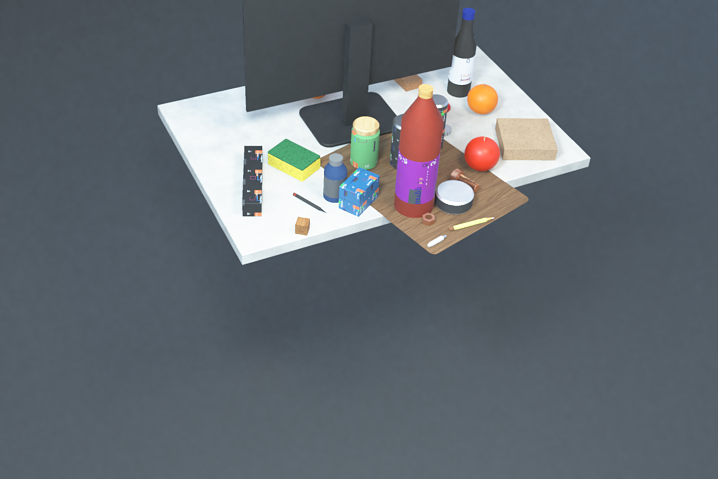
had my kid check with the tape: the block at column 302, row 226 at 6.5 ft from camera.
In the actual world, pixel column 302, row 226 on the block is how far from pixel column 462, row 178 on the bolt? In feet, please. 1.2
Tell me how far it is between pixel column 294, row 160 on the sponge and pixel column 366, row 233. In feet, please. 2.8
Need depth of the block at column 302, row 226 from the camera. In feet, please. 6.5
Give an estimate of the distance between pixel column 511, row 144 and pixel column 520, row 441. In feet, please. 2.3
